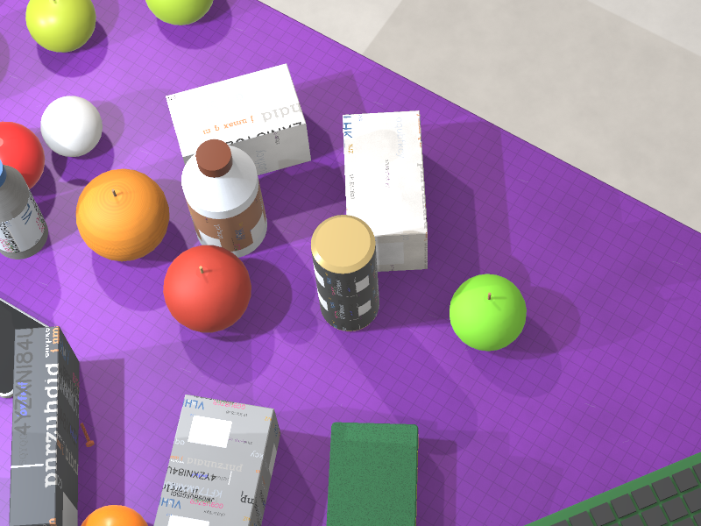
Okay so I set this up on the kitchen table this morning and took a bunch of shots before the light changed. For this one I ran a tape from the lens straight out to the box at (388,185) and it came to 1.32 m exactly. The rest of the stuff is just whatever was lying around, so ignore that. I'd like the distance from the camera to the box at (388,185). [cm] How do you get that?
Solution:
Distance ≈ 132.0 cm (your figure)
No estimate is needed, so the answer is 132.0 cm.
